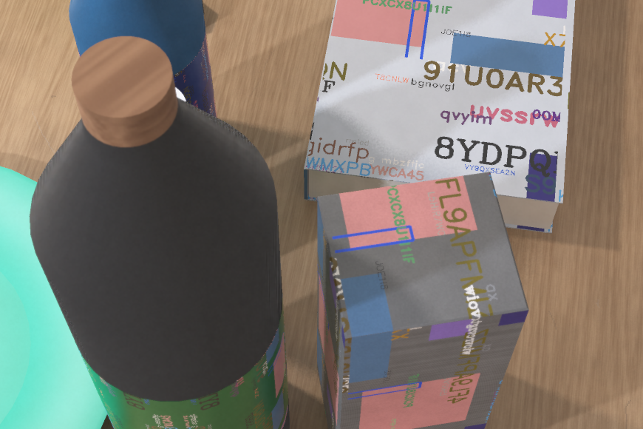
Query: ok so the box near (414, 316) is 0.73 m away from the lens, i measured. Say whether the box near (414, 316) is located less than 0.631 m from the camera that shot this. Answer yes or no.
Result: No.
